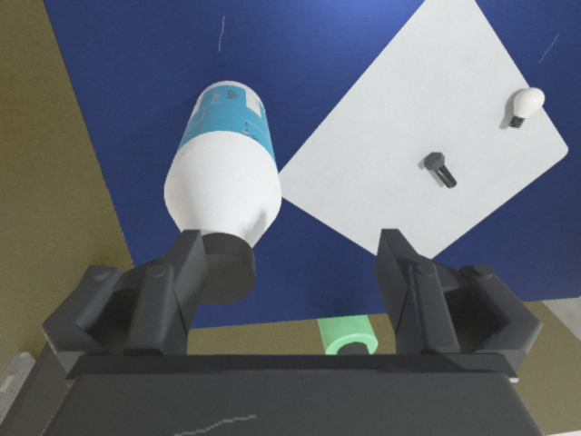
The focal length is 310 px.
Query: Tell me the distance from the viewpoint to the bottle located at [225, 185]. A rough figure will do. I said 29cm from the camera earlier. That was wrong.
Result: 15cm
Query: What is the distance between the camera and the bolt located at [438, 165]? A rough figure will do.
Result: 33cm
